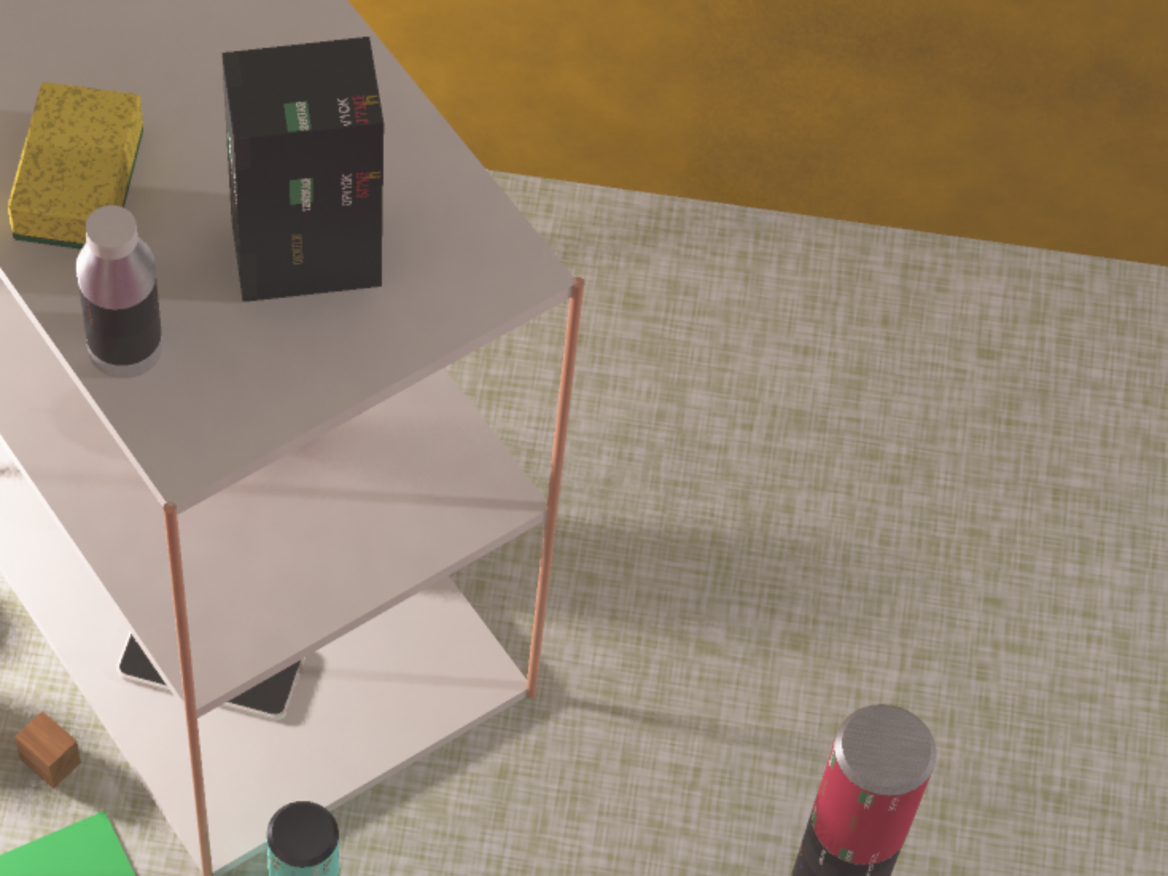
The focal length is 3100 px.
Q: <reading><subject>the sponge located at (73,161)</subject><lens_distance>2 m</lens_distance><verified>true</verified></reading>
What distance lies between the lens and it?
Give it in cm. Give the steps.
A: Depth = 200.0 cm (given)
So the depth is 200.0 cm.
